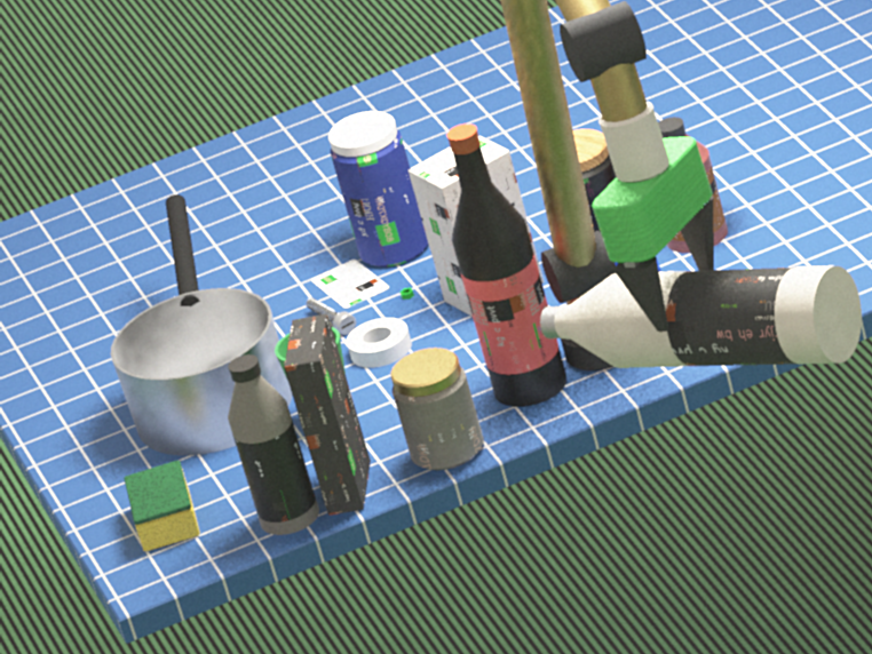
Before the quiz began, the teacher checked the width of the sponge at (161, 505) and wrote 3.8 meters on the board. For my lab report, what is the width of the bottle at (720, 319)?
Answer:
0.09 meters
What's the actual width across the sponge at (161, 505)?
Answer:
It looks closer to 0.06 meters, so I'd double-check that 3.8 meters.
